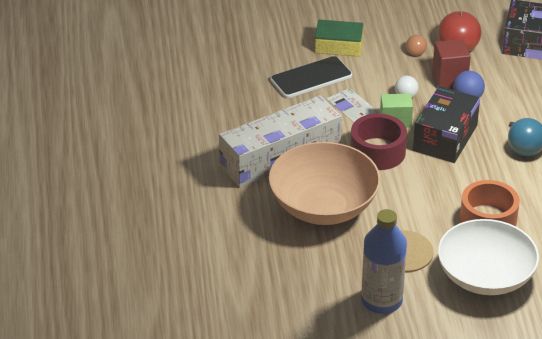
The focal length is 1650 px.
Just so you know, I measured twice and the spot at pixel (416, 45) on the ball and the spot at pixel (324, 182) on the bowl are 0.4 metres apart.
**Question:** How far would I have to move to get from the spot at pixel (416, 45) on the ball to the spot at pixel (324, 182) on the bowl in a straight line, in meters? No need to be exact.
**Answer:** 0.4 metres

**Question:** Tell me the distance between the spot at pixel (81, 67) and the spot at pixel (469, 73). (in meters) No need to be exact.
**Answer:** 0.7 metres

